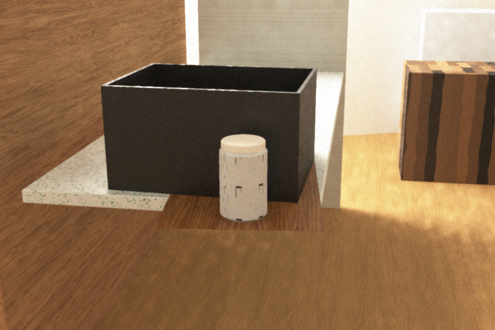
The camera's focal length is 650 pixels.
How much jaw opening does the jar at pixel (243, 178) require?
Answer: 85 millimeters.
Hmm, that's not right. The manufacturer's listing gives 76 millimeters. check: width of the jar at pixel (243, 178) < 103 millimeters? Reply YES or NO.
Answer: YES.
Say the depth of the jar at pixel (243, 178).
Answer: 1032 millimeters.
